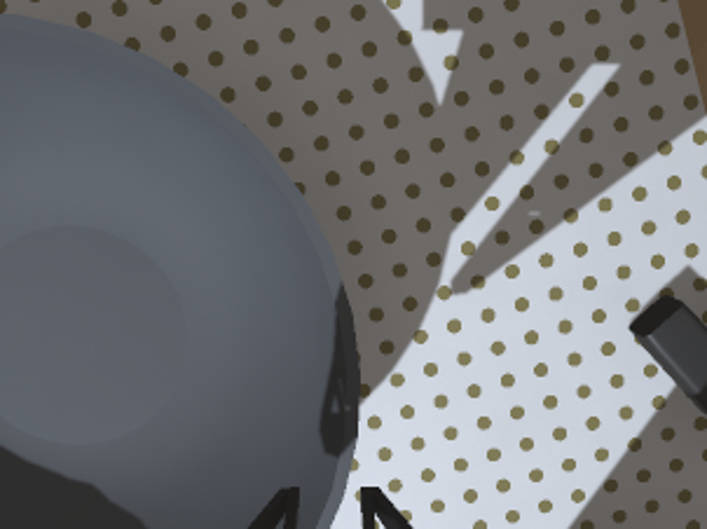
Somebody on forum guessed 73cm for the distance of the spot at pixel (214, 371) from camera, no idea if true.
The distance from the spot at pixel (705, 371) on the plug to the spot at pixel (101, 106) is 18cm.
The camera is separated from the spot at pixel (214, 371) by 19cm.
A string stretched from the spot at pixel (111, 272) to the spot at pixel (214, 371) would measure 4cm.
